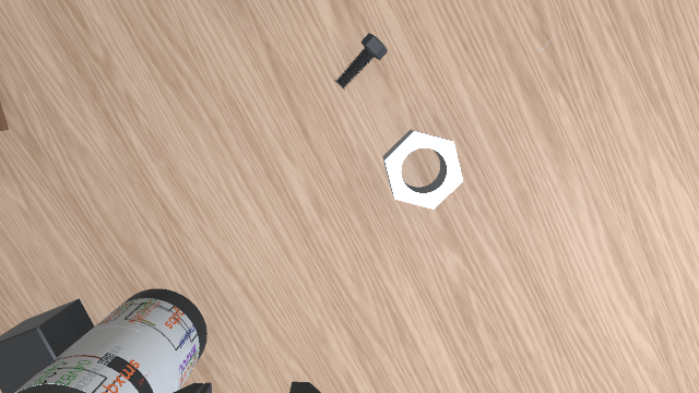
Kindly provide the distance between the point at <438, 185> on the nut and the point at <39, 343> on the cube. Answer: 23.6 cm.
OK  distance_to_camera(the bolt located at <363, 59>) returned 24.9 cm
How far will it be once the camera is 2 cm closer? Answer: 22.9 cm.
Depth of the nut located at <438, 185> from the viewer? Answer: 25.4 cm.
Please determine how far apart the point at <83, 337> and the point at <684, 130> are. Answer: 34.6 cm.
